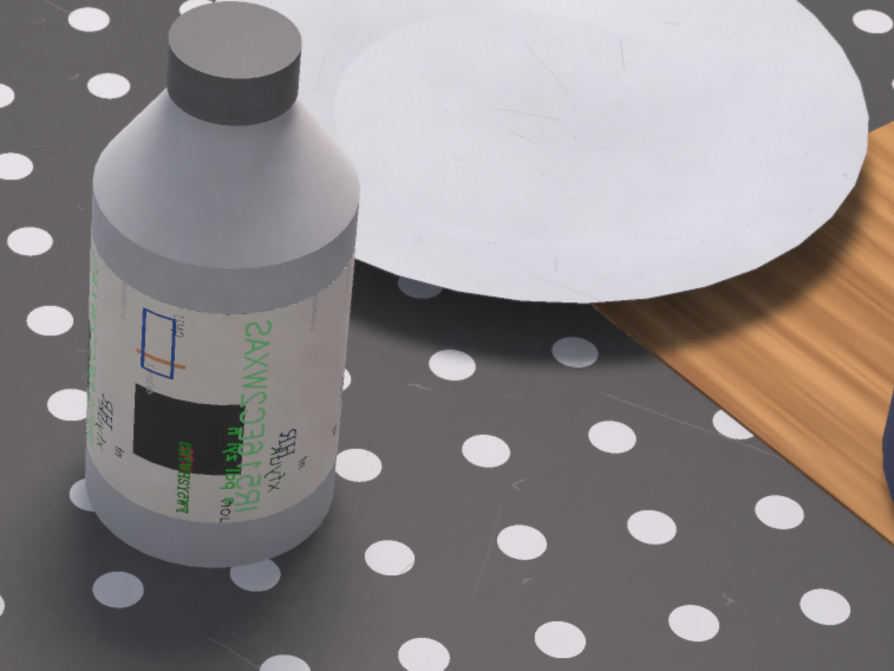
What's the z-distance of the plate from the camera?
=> Approx. 94.7 centimetres.
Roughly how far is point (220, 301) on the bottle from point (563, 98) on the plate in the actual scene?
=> Approx. 23 centimetres.
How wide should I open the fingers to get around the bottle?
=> Approx. 6.1 centimetres.
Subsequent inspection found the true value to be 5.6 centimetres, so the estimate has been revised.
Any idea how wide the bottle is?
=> 5.6 centimetres.
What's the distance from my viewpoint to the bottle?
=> Approx. 68.7 centimetres.
